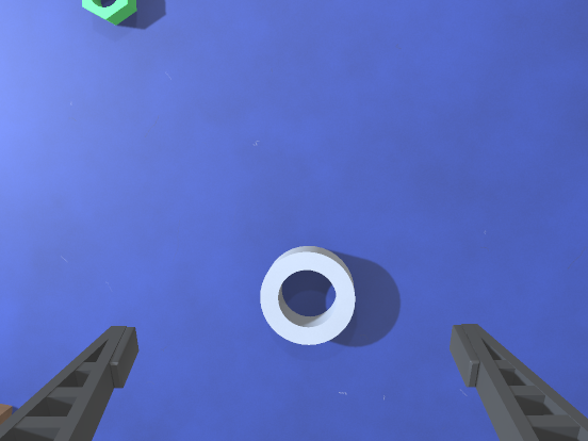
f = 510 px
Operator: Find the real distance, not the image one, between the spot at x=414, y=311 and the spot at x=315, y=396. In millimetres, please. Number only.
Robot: 78
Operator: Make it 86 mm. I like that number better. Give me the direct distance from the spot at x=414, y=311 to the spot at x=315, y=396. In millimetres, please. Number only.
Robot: 78
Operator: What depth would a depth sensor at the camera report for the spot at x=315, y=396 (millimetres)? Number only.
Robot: 307
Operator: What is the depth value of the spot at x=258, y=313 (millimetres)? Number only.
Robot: 304
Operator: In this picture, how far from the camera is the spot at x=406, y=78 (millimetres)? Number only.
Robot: 280
